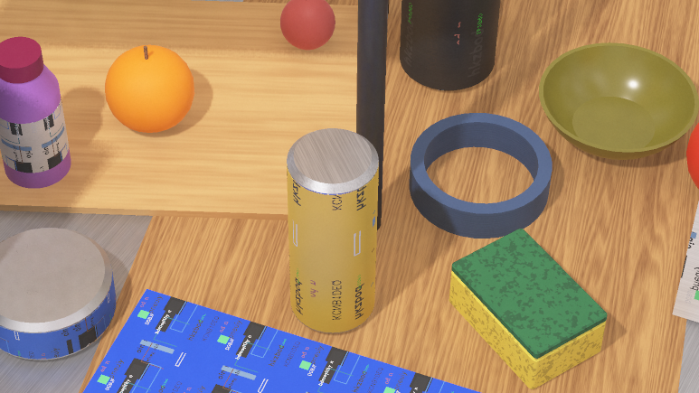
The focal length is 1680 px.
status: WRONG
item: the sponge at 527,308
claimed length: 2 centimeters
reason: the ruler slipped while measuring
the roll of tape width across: 9 centimeters
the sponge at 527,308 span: 9 centimeters
